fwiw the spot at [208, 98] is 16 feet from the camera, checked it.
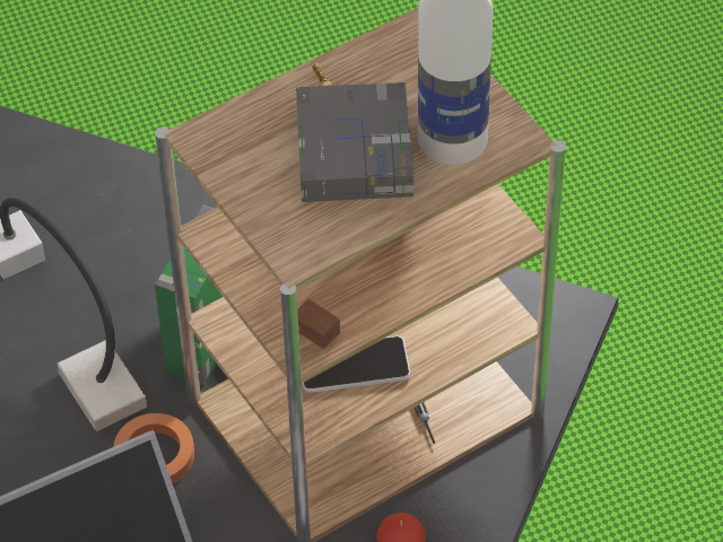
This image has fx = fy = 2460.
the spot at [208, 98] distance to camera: 16 feet.
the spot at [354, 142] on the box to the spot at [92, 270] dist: 2.6 feet.
